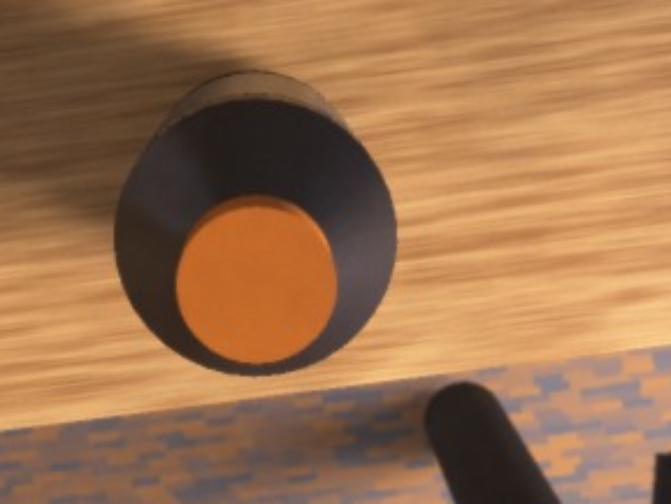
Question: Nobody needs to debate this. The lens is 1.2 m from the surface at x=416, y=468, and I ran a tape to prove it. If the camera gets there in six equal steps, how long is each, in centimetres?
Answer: 20

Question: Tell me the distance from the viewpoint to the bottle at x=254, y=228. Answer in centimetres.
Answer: 19.2

